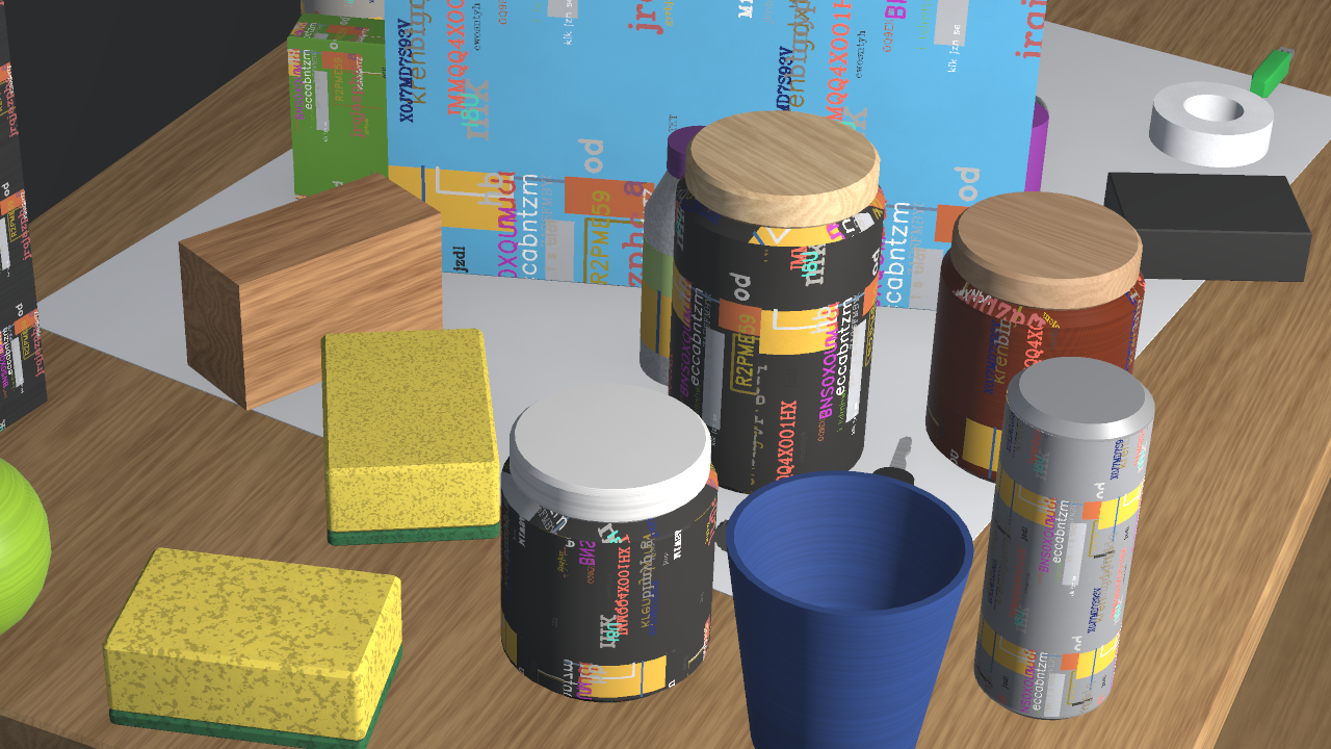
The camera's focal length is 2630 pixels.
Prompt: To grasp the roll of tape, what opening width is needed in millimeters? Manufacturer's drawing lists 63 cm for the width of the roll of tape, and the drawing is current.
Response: That 63 cm doesn't fit this picture. I'd estimate 63 mm.

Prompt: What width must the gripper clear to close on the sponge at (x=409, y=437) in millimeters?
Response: 70 mm

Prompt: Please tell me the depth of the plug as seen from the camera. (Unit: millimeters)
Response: 1456 mm

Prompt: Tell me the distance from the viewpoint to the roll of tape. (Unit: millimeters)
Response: 1386 mm

